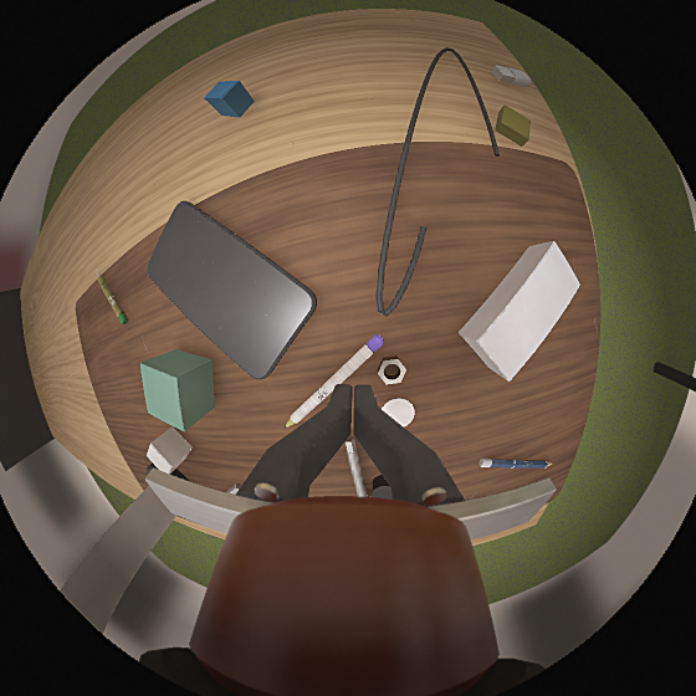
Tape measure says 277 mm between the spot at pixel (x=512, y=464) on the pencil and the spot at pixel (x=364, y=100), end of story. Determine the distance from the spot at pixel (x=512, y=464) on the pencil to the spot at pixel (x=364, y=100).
Straight line: 277 mm.
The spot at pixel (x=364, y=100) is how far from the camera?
That's 91 mm.
